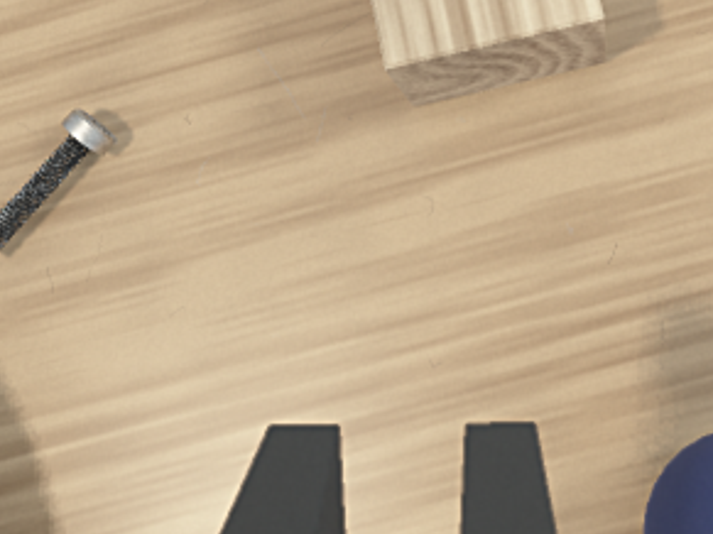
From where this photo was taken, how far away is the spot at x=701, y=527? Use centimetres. 19.7 cm.
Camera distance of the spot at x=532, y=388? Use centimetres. 24.2 cm.
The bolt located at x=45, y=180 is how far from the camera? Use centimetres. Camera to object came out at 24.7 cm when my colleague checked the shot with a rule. 24.7 cm.
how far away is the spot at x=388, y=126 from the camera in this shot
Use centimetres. 24 cm.
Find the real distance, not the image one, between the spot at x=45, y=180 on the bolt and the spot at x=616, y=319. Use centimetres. 11.9 cm.
